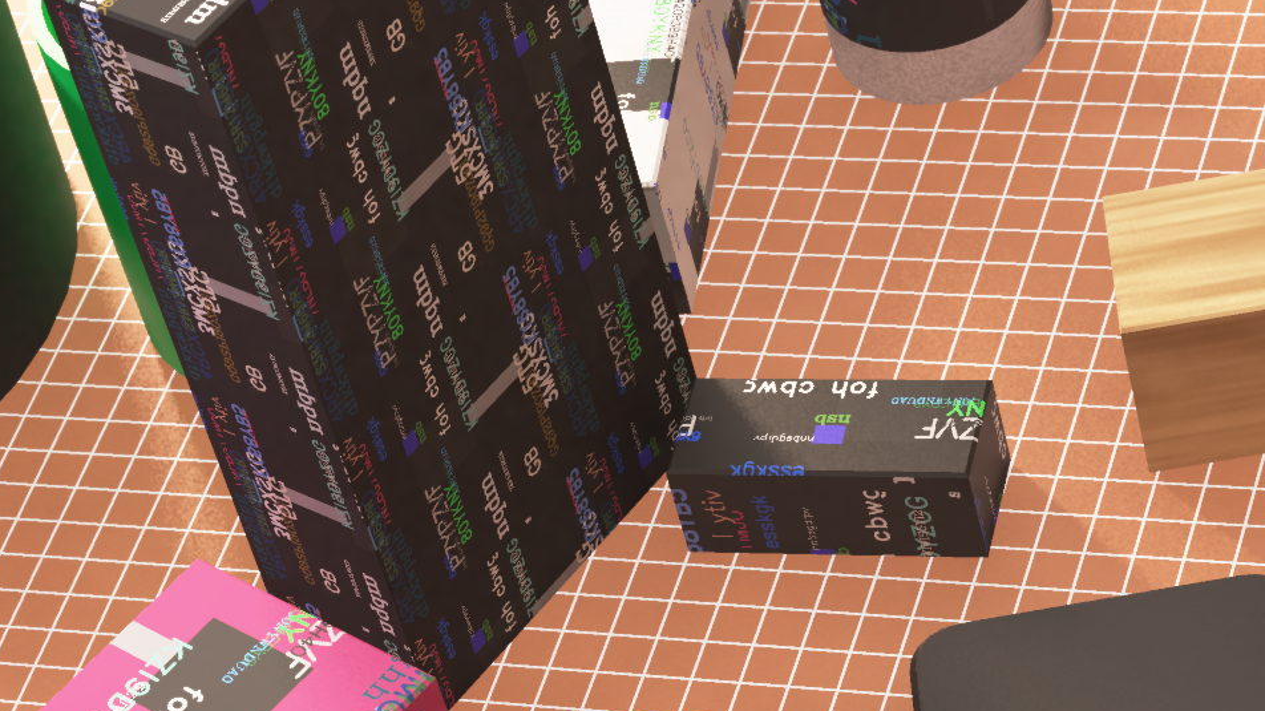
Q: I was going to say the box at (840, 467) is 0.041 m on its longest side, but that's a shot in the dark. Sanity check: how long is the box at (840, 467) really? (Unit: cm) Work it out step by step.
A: Distance: about 100.1 cm
Opposite edges: (669, 466), (1007, 469)
Apparent span = sqrt((1007 - 669)^2 + (469 - 466)^2) = 338 px
Focal length: about 5130 px
Physical span = distance * apparent span / focal length = 100.1 * 338 / 5130 = 6.6 cm
